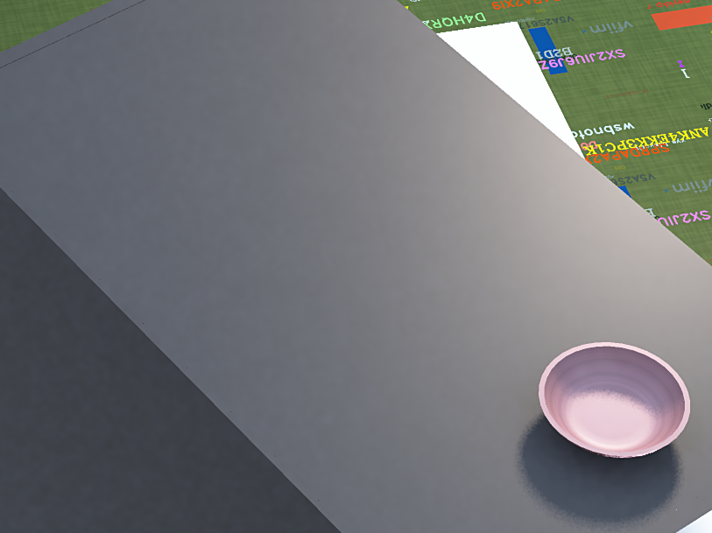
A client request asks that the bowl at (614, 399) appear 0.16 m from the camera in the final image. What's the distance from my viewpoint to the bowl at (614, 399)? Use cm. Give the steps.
True size ≈ 8.3 cm
Opposite edges: (539, 399), (689, 399)
Size in the image = 689 − 539 = 150 px
Focal length ≈ 2830 px
Distance = focal length × true size ÷ size in the image = 2830 × 8.3 ÷ 150 = 156.6 cm
